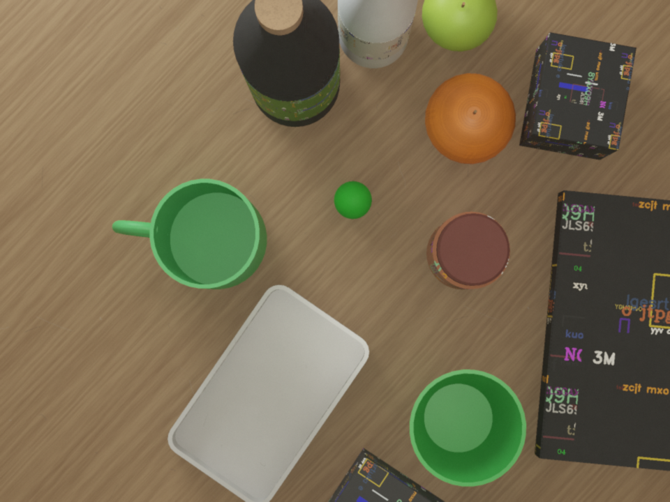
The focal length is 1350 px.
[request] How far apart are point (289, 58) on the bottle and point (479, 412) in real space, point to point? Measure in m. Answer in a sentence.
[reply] As the crow flies, point (289, 58) on the bottle to point (479, 412) is 0.373 meters.
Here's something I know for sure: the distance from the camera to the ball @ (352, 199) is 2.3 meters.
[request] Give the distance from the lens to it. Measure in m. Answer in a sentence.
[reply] The distance from the camera to the ball @ (352, 199) is 2.3 meters.
